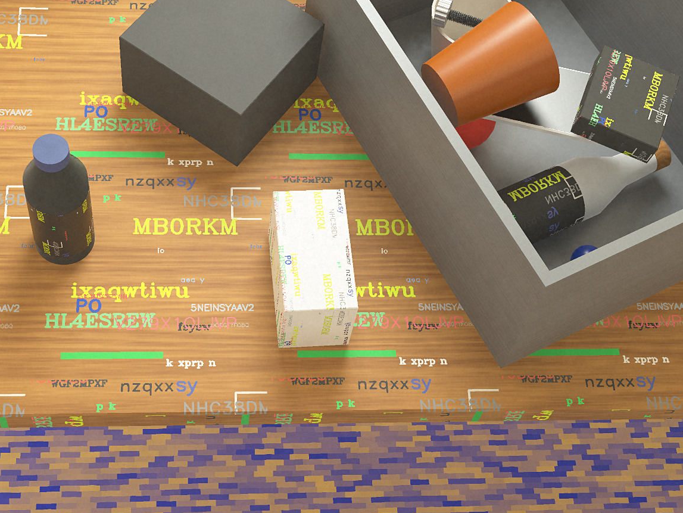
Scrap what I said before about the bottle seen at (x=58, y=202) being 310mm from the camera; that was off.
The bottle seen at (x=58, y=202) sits 1126mm from the camera.
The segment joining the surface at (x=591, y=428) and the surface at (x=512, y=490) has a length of 172mm.
